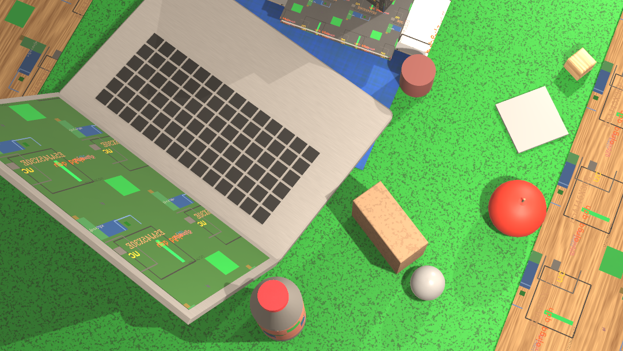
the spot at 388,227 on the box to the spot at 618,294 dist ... 97.7cm
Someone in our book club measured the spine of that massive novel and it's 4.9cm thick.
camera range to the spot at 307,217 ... 104cm
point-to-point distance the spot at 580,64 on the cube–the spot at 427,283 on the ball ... 33.9cm
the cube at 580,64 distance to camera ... 107.3cm
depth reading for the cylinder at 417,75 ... 105.9cm
